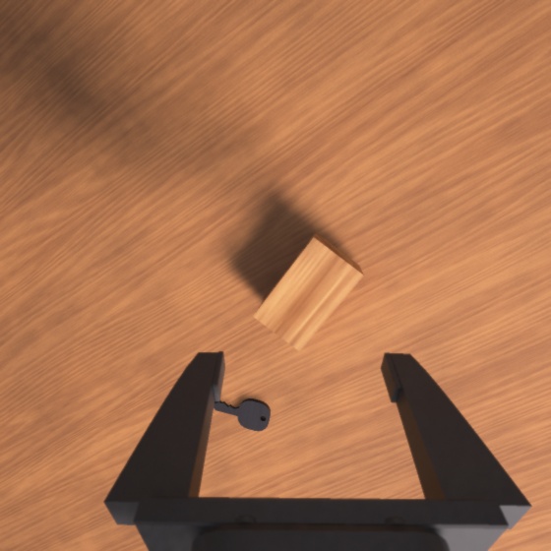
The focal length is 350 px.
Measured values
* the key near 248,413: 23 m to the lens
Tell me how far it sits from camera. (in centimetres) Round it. It looks closer to 23 cm, so I'd double-check that 23 m.
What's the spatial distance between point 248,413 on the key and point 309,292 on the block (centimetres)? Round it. ~10 cm
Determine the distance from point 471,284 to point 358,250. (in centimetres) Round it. ~7 cm
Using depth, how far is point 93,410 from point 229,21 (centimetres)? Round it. ~27 cm
